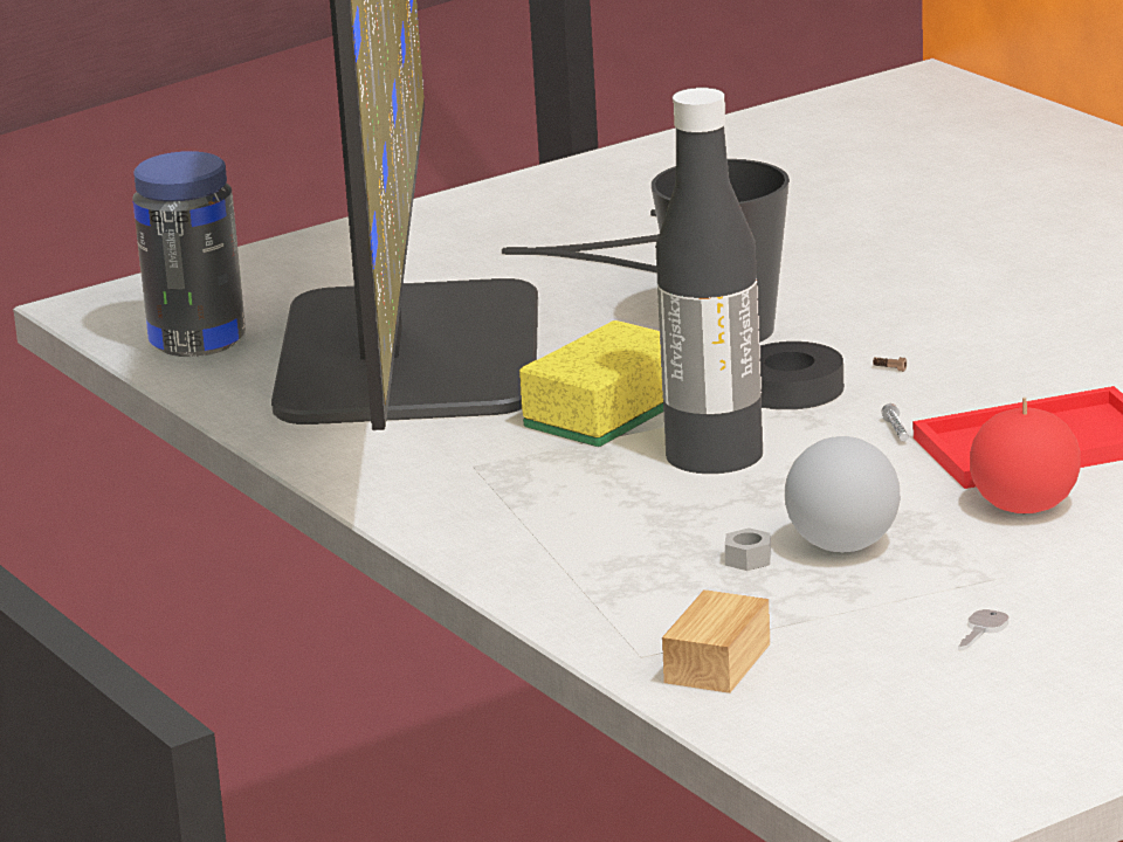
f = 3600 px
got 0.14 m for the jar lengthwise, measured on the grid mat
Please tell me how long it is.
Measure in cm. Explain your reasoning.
True size ≈ 14.0 cm (your figure)
There's nothing to calculate: the length is 14.0 cm.
